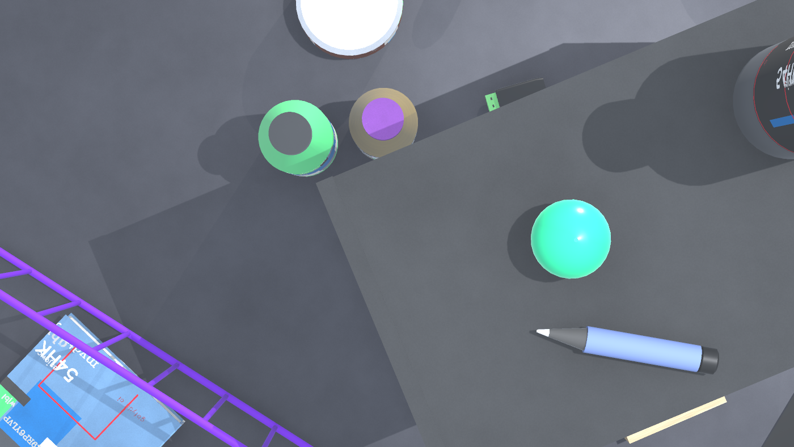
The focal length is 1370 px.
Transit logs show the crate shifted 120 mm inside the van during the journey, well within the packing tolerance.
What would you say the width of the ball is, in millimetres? Around 39 mm, I'd say.
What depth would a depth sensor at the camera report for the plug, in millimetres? It's about 1106 mm away.
